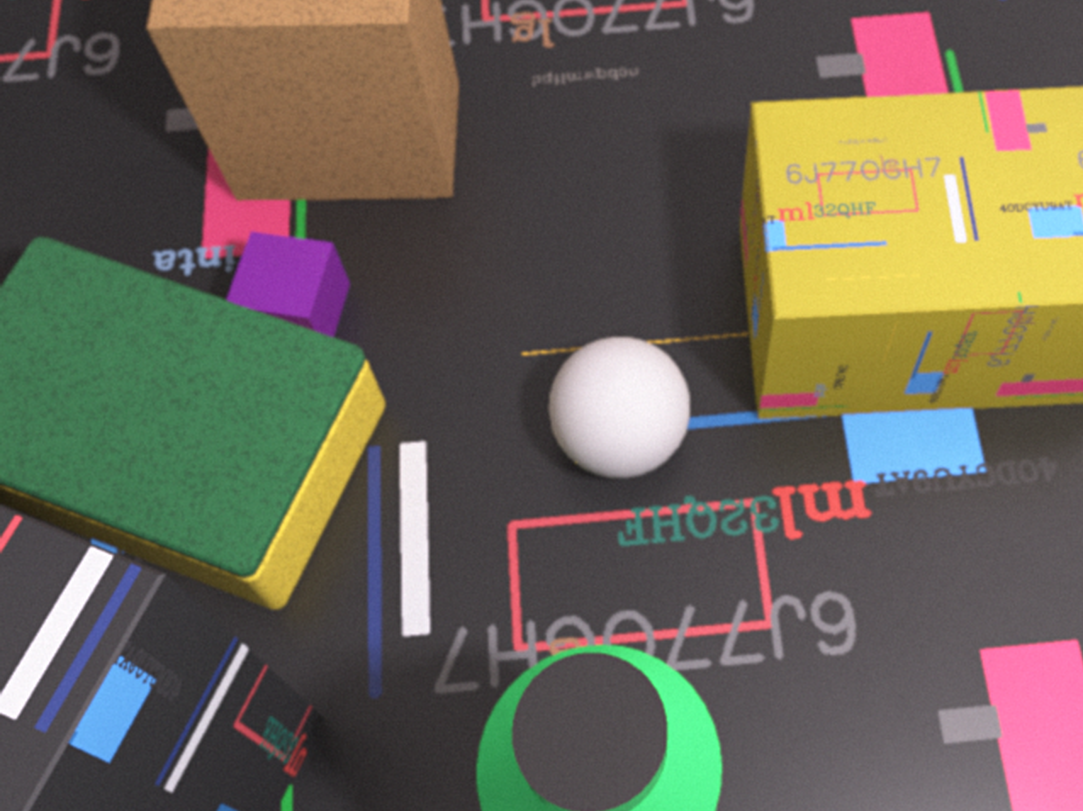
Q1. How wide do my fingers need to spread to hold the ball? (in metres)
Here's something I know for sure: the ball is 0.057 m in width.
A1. 0.057 m

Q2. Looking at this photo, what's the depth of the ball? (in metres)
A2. ~0.561 m

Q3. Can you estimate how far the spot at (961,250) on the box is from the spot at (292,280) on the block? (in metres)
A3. ~0.288 m

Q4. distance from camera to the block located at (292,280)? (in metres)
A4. ~0.611 m

